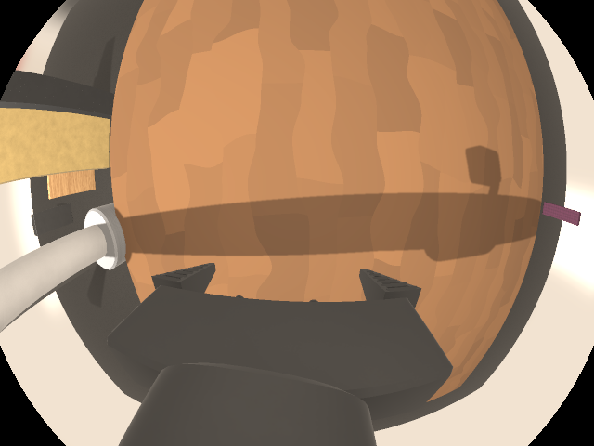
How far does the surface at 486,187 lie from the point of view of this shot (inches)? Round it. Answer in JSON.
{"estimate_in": 7}
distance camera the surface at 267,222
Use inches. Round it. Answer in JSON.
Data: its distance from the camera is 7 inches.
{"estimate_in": 7}
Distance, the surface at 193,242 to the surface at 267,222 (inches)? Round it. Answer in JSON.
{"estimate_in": 3}
